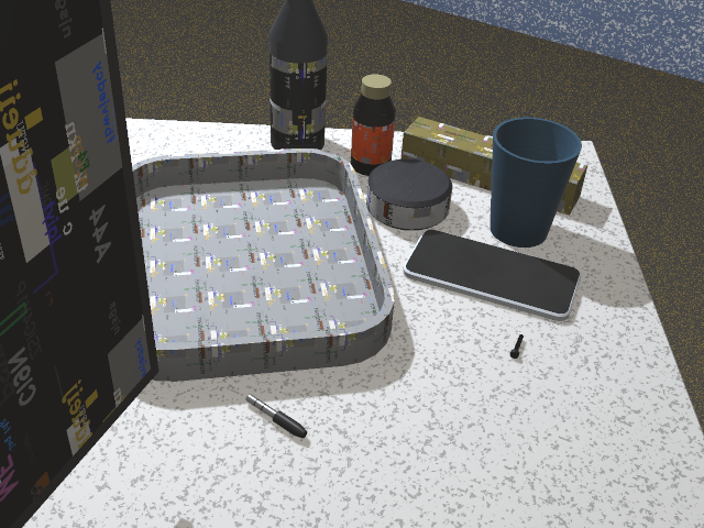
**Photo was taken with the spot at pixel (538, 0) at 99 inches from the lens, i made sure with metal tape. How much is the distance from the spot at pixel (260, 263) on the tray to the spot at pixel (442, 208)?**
Straight line: 6 inches.

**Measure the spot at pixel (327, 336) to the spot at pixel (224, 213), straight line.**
I get 7 inches.

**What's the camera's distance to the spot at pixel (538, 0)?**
That's 99 inches.

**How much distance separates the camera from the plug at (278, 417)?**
21 inches from the camera.

